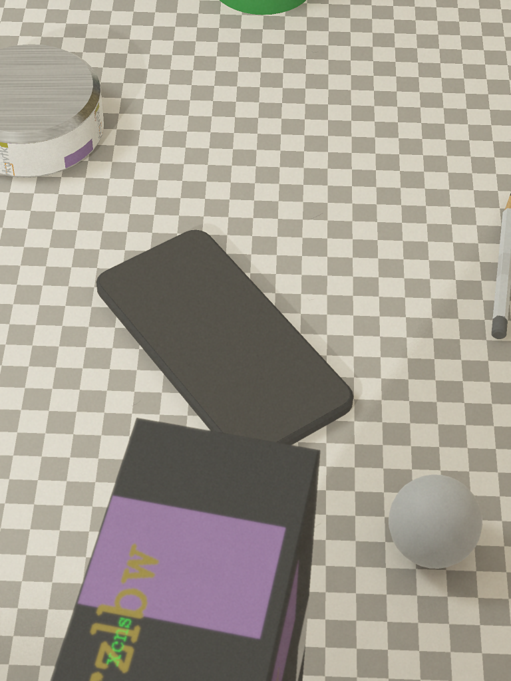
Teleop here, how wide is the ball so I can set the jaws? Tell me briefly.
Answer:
Just about 42 millimeters.
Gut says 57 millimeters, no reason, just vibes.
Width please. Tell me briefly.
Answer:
About 42 millimeters.
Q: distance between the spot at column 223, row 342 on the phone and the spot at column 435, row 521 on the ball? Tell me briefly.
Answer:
It's about 163 millimeters.
